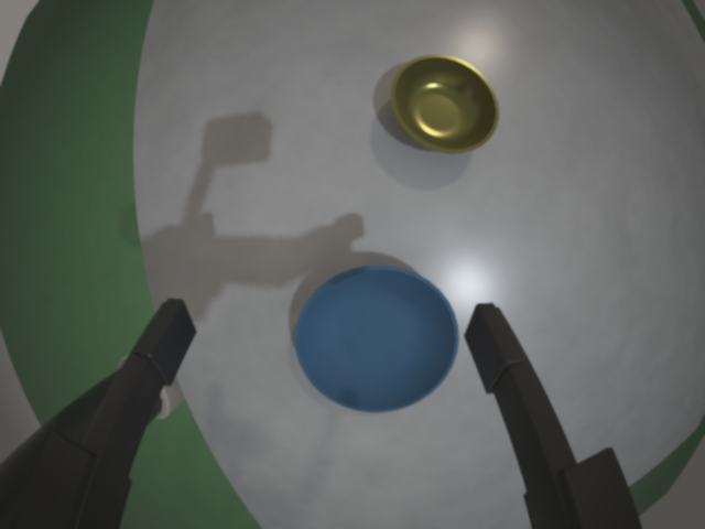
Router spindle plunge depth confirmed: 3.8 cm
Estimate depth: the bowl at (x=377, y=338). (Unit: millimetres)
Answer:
Approx. 226 millimetres
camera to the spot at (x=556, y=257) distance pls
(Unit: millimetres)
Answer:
Approx. 208 millimetres
